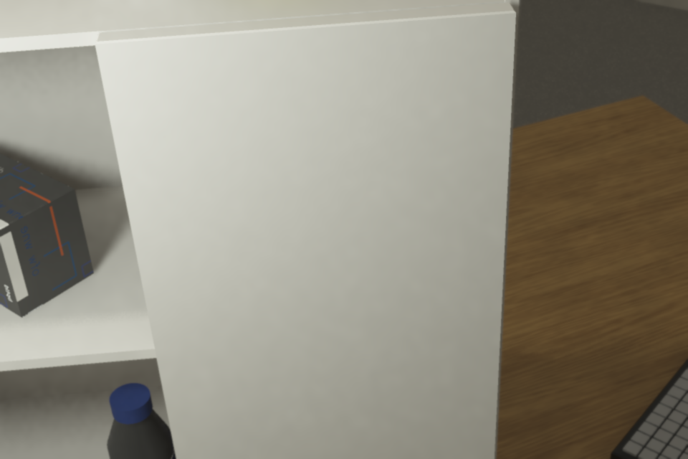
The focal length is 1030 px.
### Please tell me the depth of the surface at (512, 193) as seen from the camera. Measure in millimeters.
1662 mm.

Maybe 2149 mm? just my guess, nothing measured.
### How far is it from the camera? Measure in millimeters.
1662 mm.

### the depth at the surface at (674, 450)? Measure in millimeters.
1165 mm.

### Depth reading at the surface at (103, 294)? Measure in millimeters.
730 mm.

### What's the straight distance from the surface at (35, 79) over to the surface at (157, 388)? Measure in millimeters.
328 mm.

